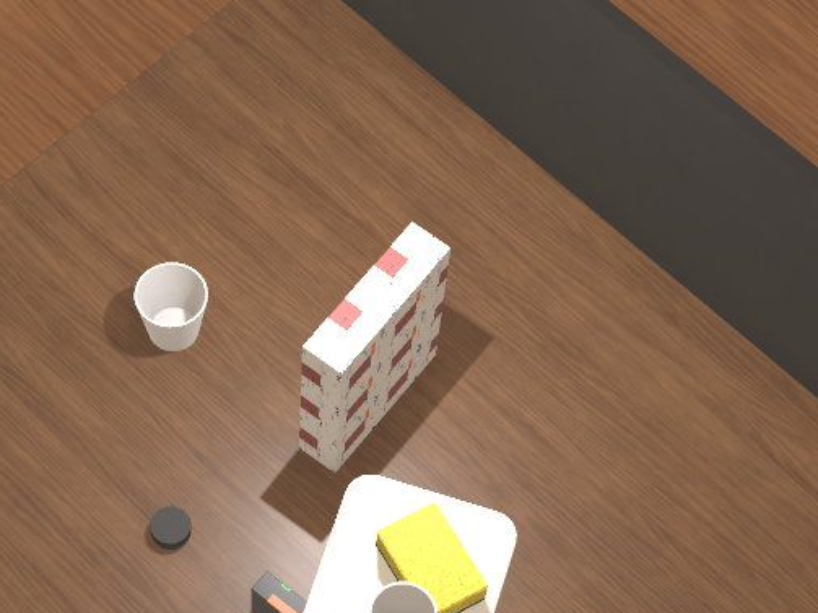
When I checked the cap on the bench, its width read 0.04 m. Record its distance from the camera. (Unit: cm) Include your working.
True size ≈ 4.0 cm (given)
Endpoints: (150, 527), (191, 527)
Size in pixels = 191 - 150 = 41 px
Focal length ≈ 2390 px
Depth = focal length × true size / size in pixels = 2390 × 4.0 / 41 = 233.2 cm
